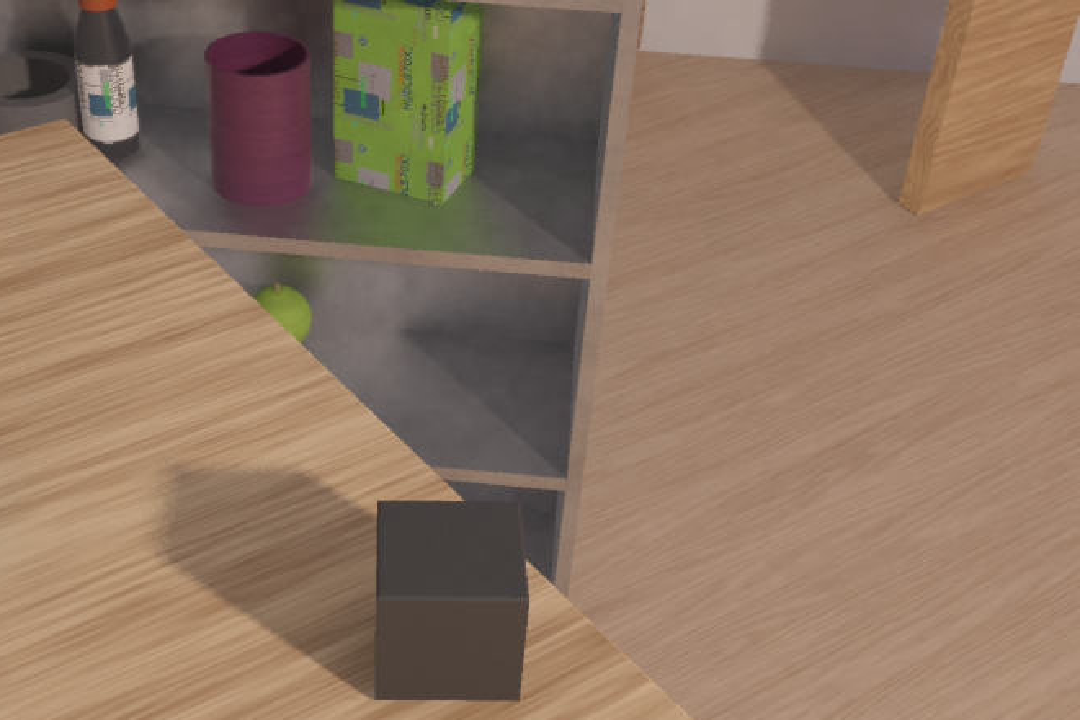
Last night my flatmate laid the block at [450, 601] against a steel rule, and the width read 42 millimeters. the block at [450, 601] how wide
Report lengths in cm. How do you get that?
True size = 4.2 cm (from the question)
Answer: 4.2 cm
